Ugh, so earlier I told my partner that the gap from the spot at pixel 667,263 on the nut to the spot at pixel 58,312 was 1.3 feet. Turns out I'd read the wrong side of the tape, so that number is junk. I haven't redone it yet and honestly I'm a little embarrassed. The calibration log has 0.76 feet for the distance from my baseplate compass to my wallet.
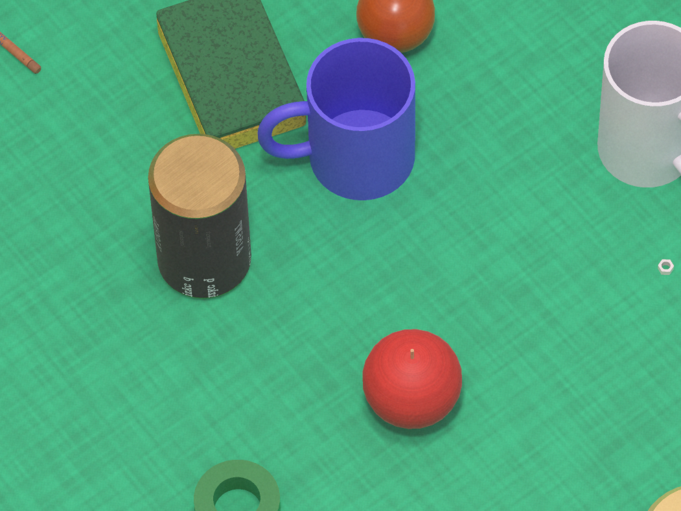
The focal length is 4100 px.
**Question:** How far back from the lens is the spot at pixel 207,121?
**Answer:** Around 9.5 feet.

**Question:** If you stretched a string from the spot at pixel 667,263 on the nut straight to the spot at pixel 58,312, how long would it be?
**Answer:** I'd say 1.4 feet.

